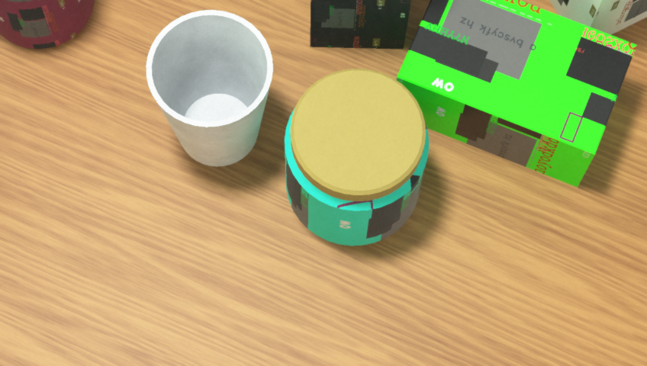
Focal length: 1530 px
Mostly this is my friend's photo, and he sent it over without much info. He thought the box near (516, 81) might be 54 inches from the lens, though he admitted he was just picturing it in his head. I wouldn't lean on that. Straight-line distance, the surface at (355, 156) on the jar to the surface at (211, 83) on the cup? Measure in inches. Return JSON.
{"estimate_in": 5.5}
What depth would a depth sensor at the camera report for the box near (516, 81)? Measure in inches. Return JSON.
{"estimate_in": 35.9}
